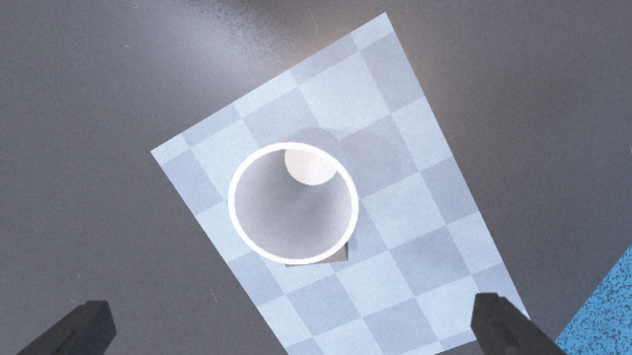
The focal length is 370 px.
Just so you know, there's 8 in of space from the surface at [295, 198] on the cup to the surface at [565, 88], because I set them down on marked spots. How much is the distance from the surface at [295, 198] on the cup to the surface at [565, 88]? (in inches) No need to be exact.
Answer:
8 in
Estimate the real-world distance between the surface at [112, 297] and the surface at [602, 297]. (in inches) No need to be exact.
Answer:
approximately 29 in
